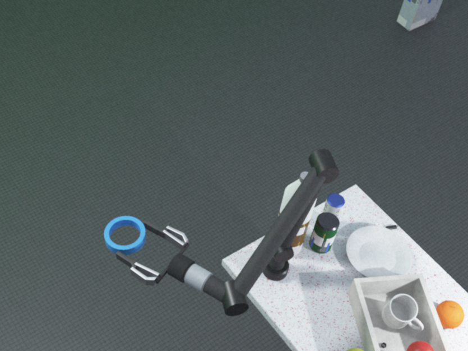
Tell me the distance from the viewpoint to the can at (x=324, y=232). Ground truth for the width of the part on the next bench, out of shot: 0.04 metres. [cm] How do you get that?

True size: about 6.3 cm
Endpoints: (313, 229), (334, 236)
Apparent size = sqrt((334 - 313)^2 + (236 - 229)^2) = 22 px
Focal length: about 680 px
Distance from the camera = focal length * true size / apparent size = 680 * 6.3 / 22 = 194.7 cm
